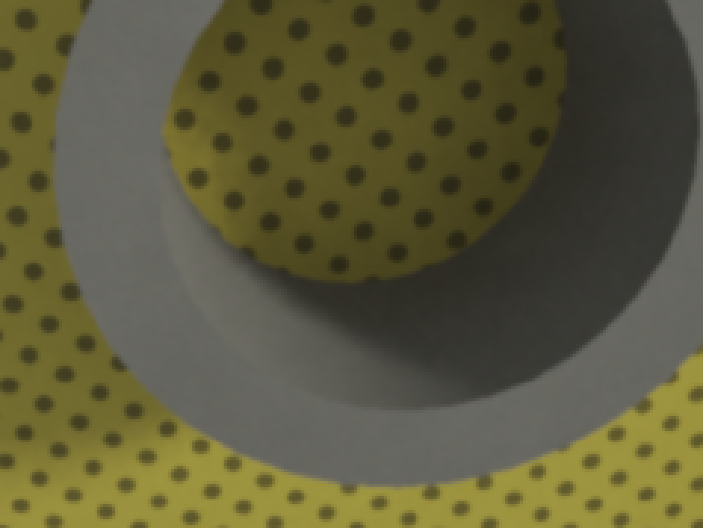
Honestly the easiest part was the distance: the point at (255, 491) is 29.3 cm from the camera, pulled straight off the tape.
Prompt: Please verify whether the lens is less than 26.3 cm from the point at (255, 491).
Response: No.

